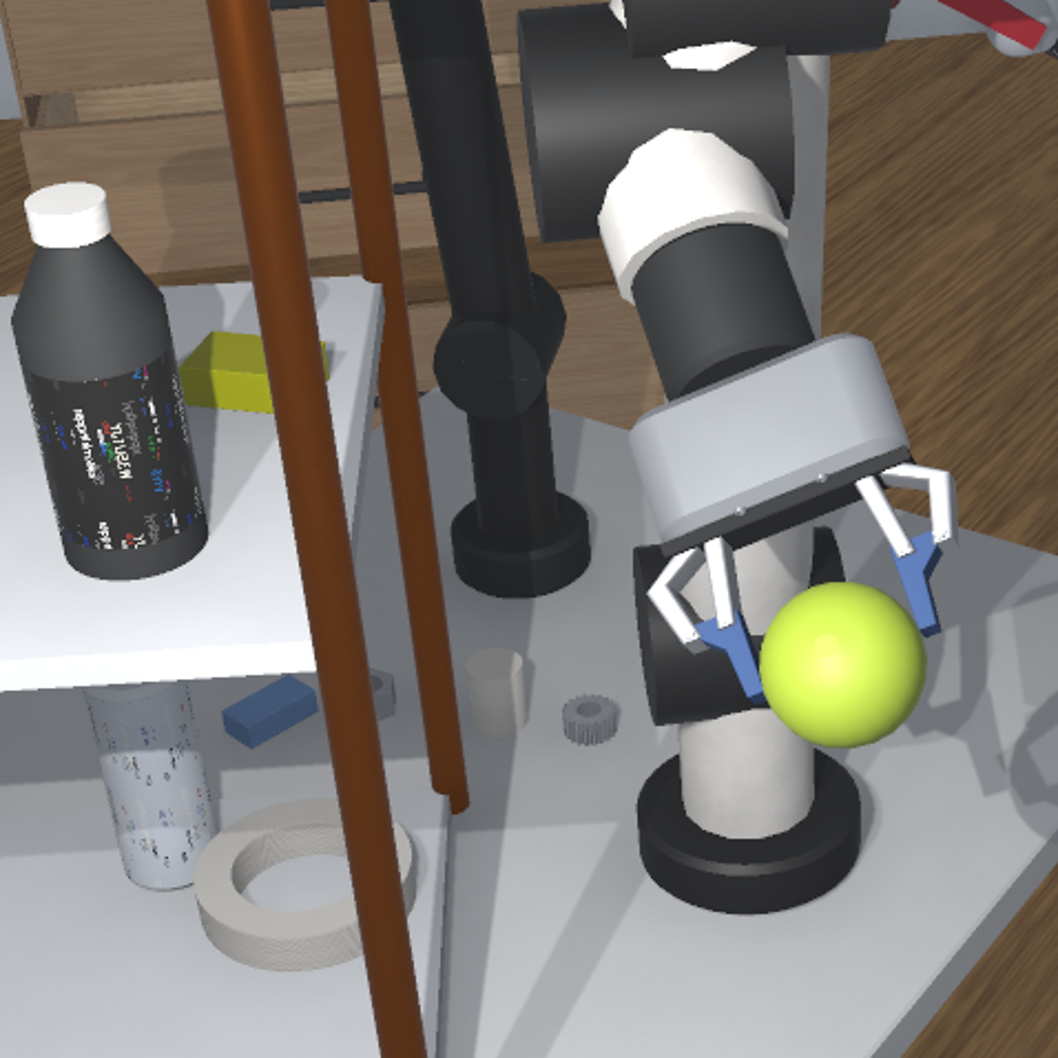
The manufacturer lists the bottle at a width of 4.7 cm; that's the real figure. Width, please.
4.7 cm
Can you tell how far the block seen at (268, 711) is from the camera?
approx. 120.1 cm
